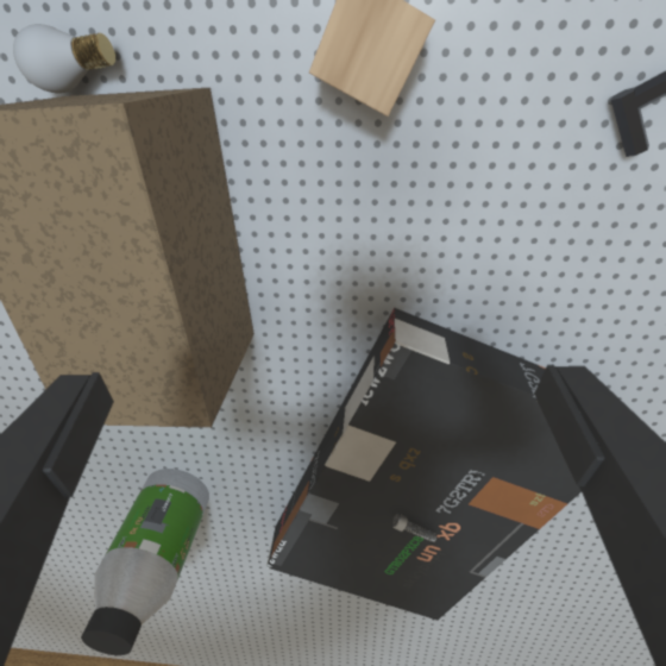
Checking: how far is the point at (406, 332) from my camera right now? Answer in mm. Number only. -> 230
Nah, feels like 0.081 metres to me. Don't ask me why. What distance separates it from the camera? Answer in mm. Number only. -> 230
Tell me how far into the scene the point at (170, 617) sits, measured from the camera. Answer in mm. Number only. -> 466
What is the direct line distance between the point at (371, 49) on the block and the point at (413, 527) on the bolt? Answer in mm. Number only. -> 259
